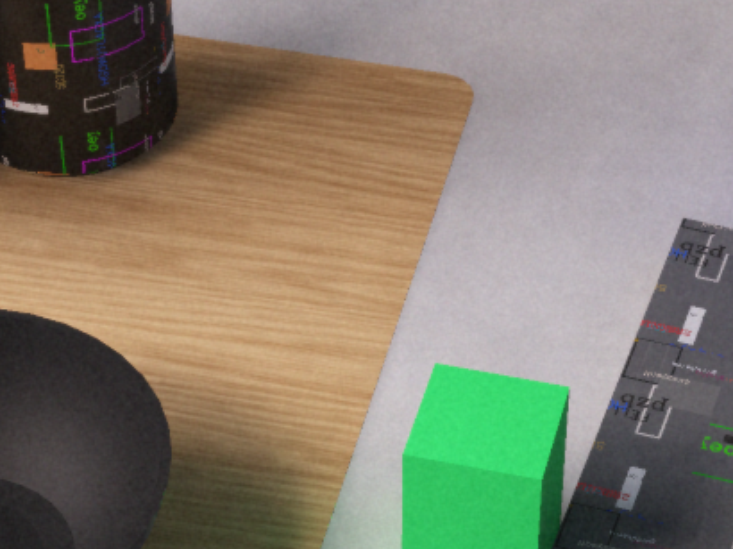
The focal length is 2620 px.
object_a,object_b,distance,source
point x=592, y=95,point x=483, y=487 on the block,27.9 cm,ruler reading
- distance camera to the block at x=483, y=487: 79.9 cm.
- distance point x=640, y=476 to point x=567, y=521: 3.2 cm.
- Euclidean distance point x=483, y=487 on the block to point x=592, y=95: 27.9 cm.
